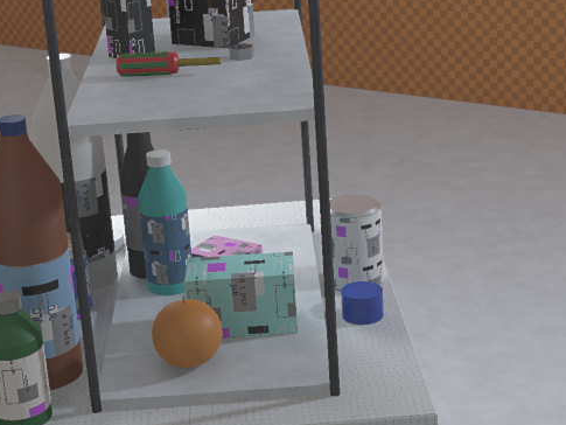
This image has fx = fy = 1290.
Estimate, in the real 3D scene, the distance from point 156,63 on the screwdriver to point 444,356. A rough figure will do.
It's about 1.6 metres.
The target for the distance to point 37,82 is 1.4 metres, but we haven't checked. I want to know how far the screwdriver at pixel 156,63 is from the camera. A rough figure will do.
Close to 1.4 metres.
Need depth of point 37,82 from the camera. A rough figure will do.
5.3 metres, roughly.
